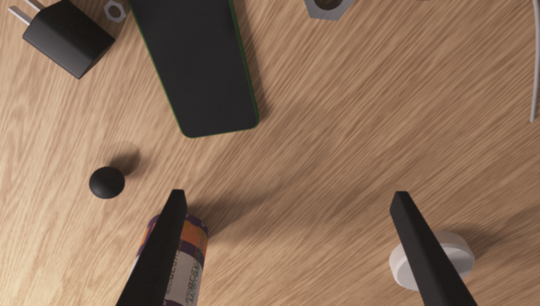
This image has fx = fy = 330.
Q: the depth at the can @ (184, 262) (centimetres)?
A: 30.3 centimeters
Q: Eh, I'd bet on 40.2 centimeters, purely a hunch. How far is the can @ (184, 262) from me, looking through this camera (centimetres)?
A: 30.3 centimeters
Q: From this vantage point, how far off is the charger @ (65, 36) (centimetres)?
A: 20.5 centimeters
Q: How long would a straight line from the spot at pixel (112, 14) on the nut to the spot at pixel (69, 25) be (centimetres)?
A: 3.1 centimeters
